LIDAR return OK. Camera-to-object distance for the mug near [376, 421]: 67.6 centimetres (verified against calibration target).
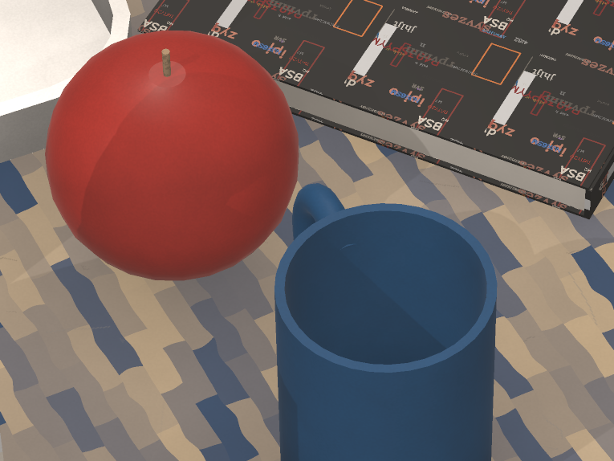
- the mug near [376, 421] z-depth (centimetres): 67.6
